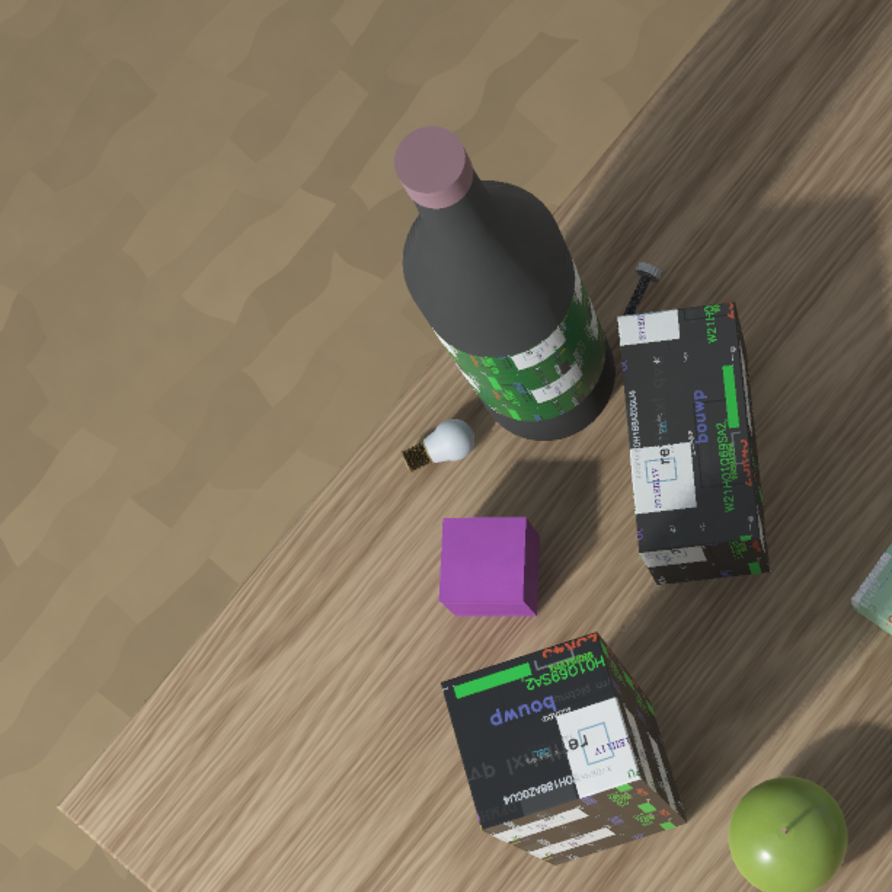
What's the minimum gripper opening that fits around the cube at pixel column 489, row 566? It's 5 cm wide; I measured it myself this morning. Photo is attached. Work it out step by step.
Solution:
Physical size: about 5.0 cm (given)
So the width is 5.0 cm.
